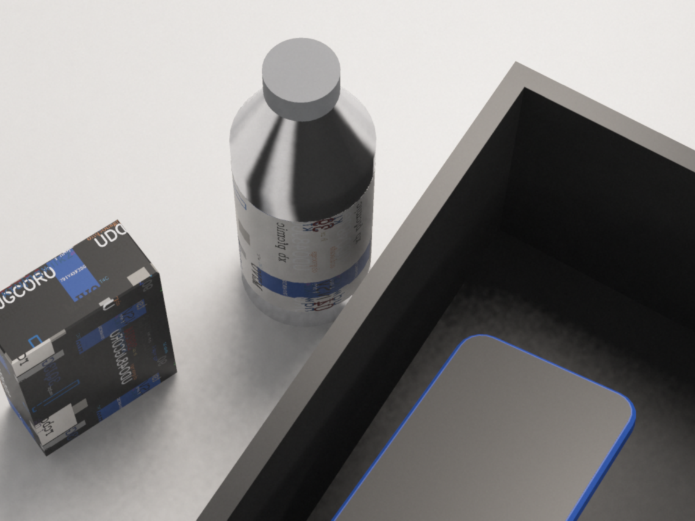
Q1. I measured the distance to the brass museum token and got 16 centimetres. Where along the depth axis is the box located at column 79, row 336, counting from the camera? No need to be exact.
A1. roughly 69 centimetres

